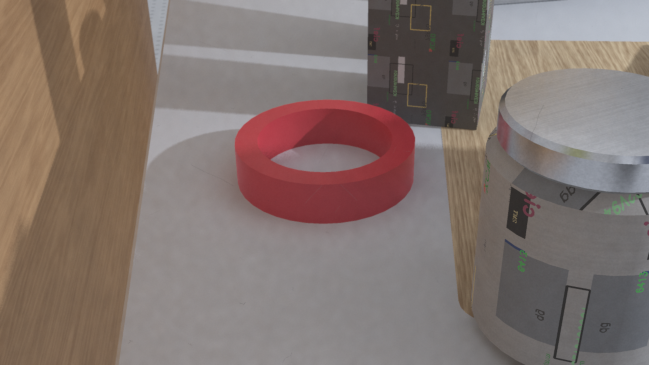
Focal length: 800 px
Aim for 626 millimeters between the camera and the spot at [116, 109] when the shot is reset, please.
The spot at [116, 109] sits 841 millimeters from the camera.
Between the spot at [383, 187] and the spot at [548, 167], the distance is 150 millimeters.
